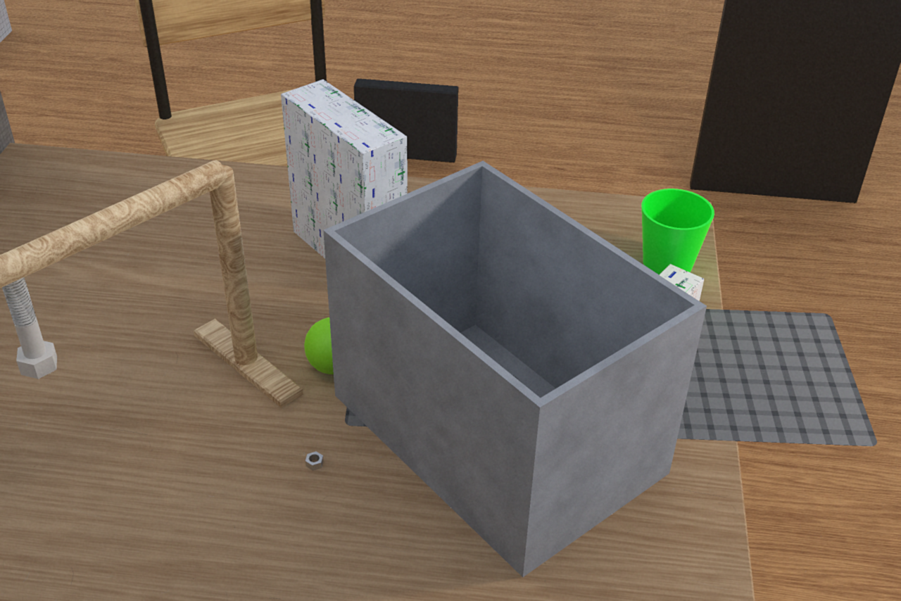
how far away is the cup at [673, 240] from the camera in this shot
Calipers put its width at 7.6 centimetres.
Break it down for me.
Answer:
Actual size = 7.6 cm (your figure)
Edge pixels: (642, 231), (707, 231)
Apparent size = 707 - 642 = 65 px
Focal length ≈ 1070 px
Depth = focal length * actual size / apparent size = 1070 * 7.6 / 65 = 125.1 cm
